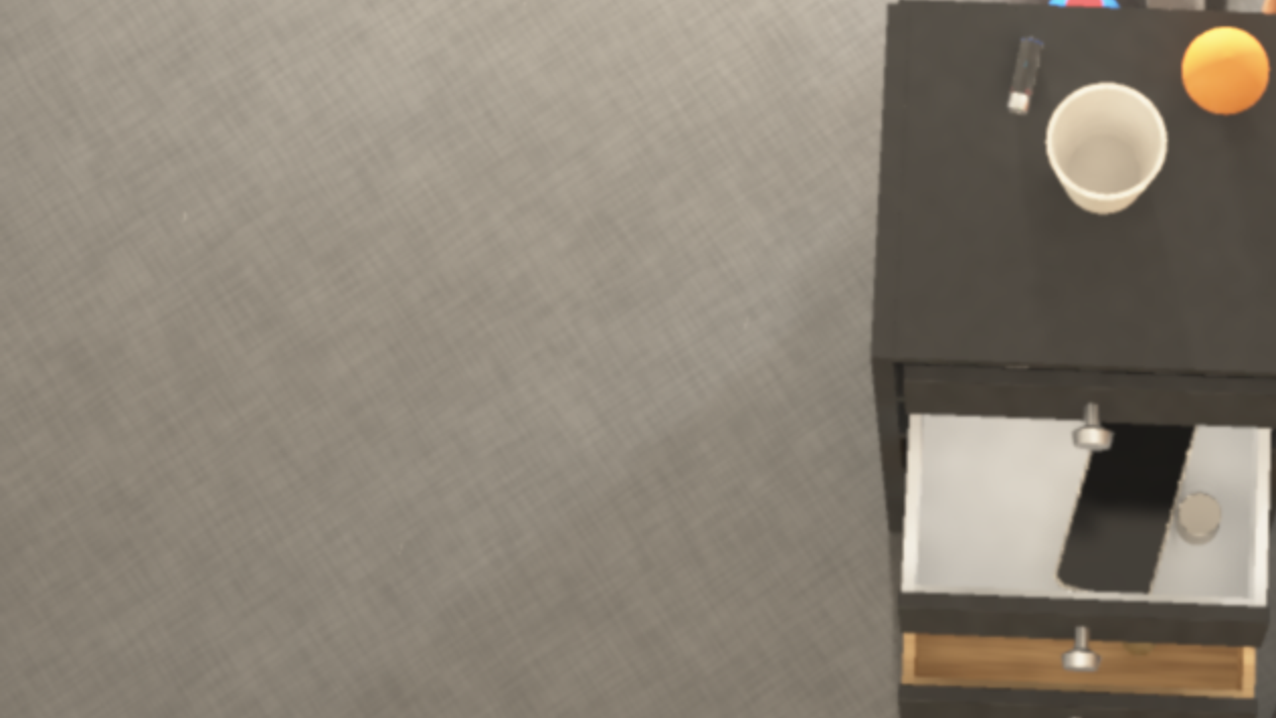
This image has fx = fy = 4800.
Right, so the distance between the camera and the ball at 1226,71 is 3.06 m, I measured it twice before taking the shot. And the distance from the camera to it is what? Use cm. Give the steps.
Distance from the camera = 306.0 cm, as given
No estimate is needed, so the answer is 306.0 cm.
